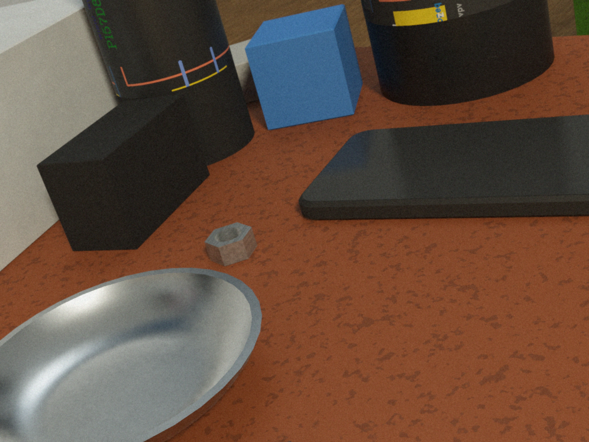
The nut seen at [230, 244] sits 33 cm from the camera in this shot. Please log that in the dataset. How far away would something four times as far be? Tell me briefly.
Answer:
It works out to 132 cm.
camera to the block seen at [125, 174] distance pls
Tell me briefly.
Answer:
The camera is 36.2 cm from the block seen at [125, 174].
